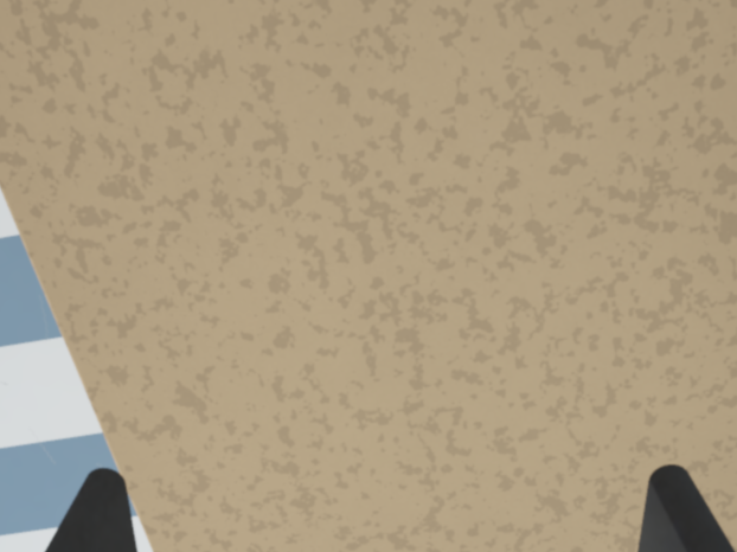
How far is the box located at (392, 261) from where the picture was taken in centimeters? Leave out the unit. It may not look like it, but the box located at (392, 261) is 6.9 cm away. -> 6.9
